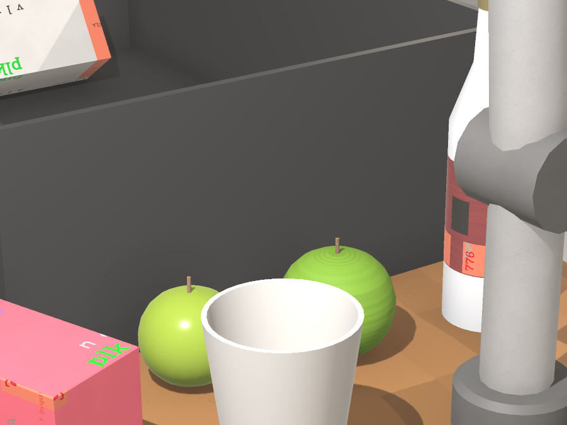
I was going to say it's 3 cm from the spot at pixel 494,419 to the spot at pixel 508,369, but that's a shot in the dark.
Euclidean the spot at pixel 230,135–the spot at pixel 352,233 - 13.4 cm
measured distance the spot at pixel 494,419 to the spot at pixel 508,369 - 2.9 cm
